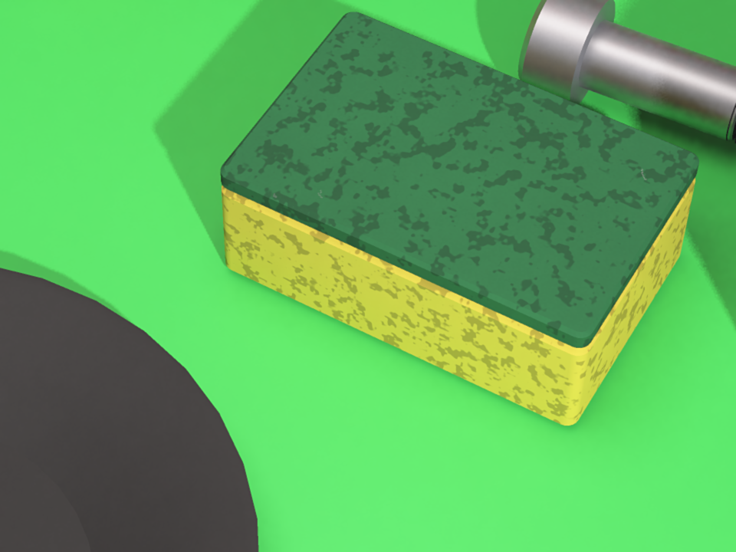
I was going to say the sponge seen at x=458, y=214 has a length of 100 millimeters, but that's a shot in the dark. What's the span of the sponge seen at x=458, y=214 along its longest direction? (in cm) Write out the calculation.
Depth ≈ 55.5 cm
Edges: (261, 117), (651, 300)
Apparent size = √((651 - 261)² + (300 - 117)²) = 431 px
Focal length ≈ 2210 px
True size = depth × apparent size / focal length = 55.5 × 431 / 2210 = 10.8 cm
